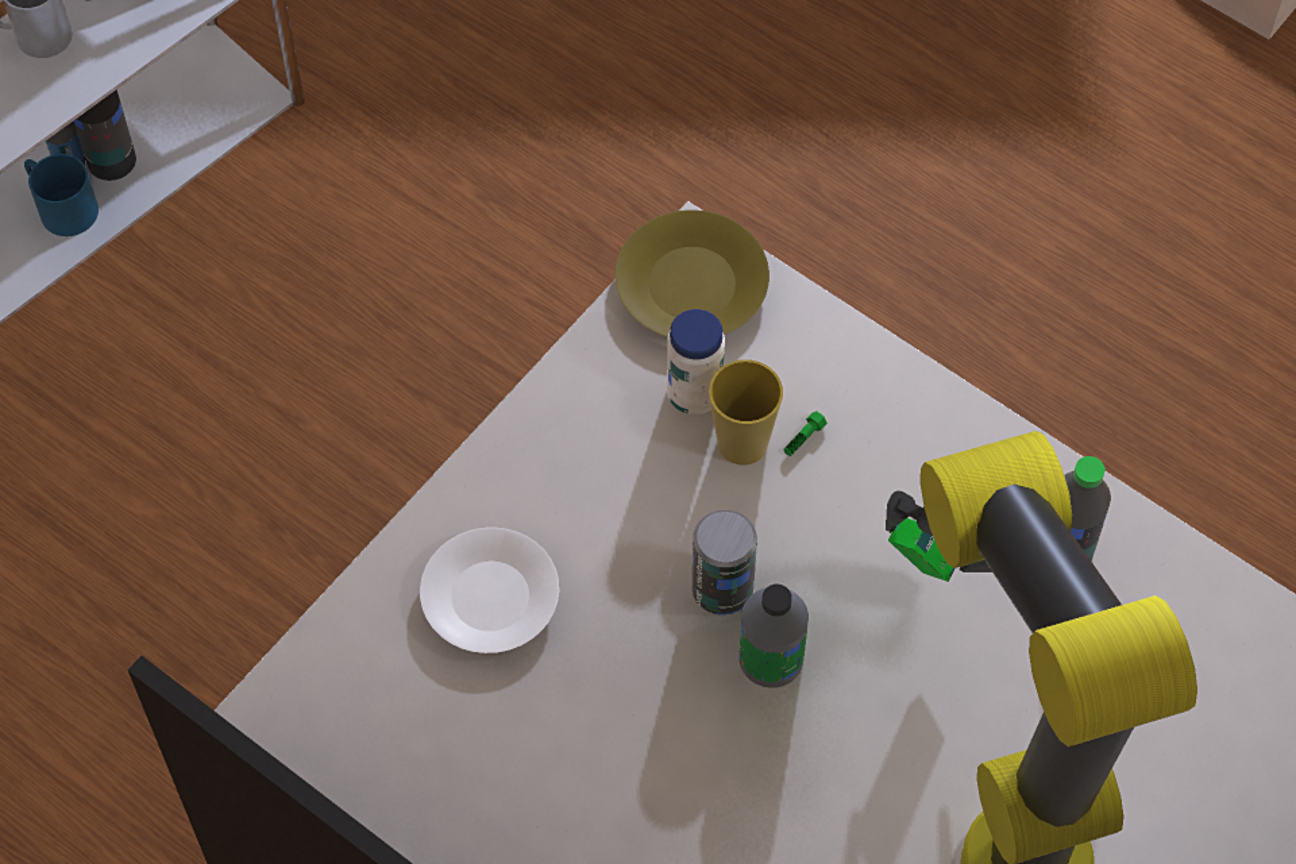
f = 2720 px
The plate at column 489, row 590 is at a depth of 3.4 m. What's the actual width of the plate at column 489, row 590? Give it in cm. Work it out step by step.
Distance from the camera ≈ 340.0 cm (given)
Edge pixels: (420, 589), (558, 589)
Size in the image = 558 − 420 = 138 px
True size = distance from the camera × size in the image / focal length = 340.0 × 138 / 2720 = 17.2 cm
